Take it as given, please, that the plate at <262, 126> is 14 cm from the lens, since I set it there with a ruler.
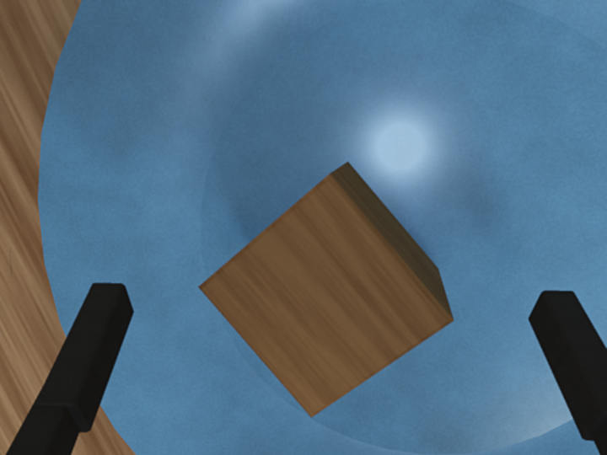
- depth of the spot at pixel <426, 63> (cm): 12.8
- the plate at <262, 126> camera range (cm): 14
